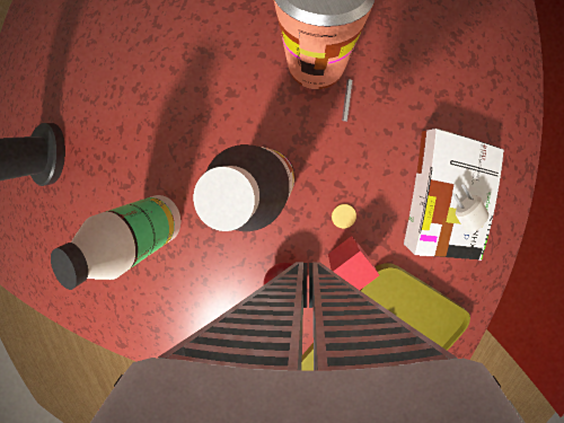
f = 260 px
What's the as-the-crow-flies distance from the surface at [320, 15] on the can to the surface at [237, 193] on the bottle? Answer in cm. Around 9.4 centimetres
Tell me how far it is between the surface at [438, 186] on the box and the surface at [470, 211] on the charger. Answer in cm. Around 3.8 centimetres
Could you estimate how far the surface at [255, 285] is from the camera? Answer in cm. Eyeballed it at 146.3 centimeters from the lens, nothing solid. Around 27.5 centimetres
